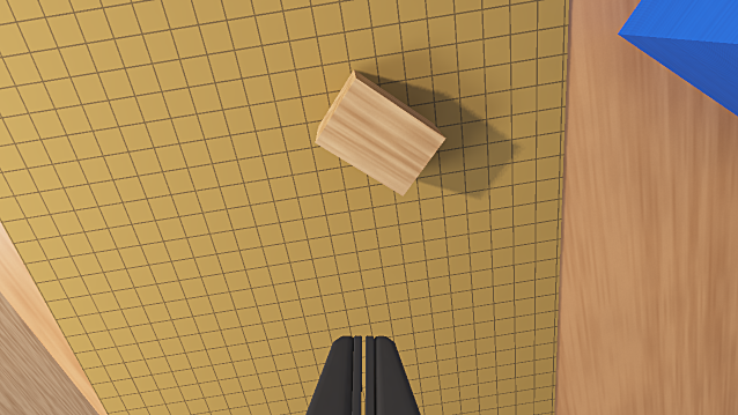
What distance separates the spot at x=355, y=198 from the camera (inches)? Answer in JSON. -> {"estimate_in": 9.6}
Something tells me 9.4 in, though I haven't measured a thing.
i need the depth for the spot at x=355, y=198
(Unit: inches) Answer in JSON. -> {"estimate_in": 9.6}
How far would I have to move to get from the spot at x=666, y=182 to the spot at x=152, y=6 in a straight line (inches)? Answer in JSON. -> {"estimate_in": 11.2}
